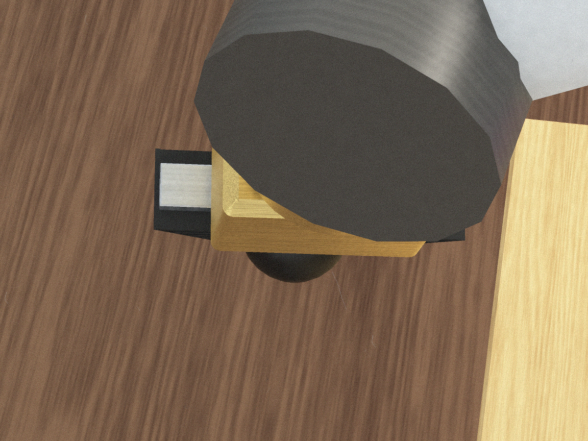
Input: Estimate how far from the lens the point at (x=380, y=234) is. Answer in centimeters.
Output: The depth is 51.6 centimetres.
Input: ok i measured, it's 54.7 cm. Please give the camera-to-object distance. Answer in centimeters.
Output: The depth is 54.7 centimetres.
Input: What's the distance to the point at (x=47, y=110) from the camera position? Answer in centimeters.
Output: Depth: 203.1 centimetres.
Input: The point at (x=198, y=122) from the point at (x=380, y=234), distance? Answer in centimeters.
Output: It comes to 147.7 centimetres.
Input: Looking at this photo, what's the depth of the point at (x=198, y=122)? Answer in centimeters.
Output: 201.6 centimetres from the camera.
